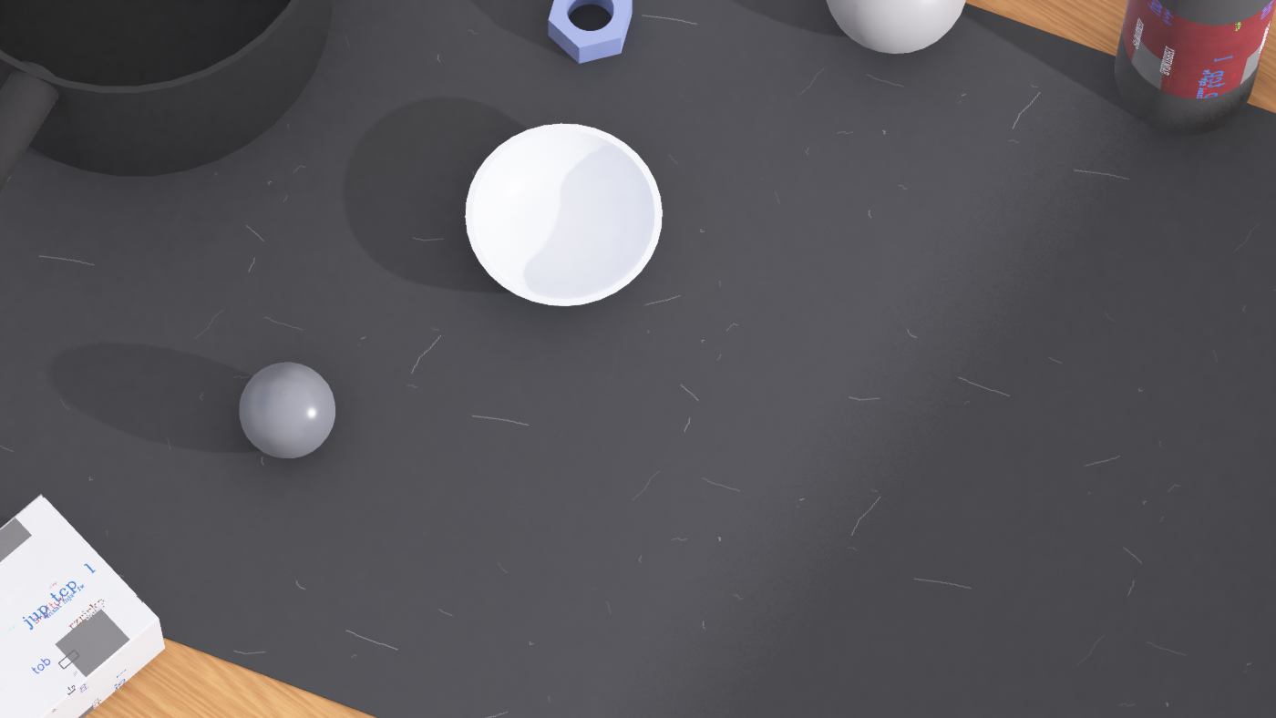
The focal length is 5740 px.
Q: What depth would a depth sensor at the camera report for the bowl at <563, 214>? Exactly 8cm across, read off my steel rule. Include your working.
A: Real size = 8.0 cm (given)
Endpoints: (466, 215), (661, 215)
Size in pixels = 661 - 466 = 195 px
Distance from the camera = focal length × real size / size in pixels = 5740 × 8.0 / 195 = 235.5 cm
